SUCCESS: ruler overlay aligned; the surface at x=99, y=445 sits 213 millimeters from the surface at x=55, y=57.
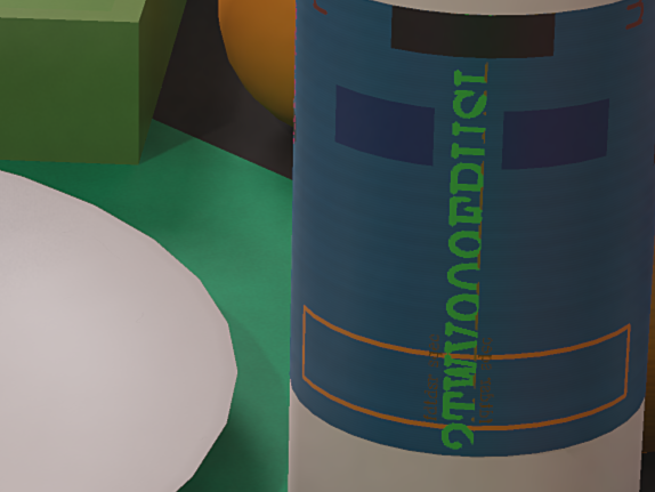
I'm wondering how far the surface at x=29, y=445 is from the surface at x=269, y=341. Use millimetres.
100 millimeters.
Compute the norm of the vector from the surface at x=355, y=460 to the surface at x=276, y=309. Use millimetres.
178 millimeters.
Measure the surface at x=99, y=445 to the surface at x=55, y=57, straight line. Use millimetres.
213 millimeters.
